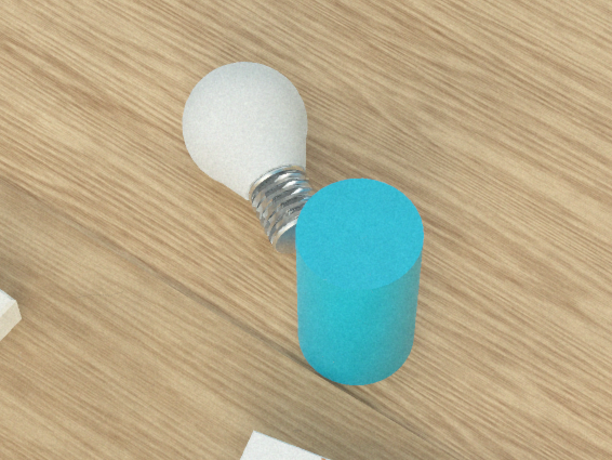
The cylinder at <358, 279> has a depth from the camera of 65.5 cm.
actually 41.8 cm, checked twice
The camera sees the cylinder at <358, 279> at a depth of 41.8 cm.
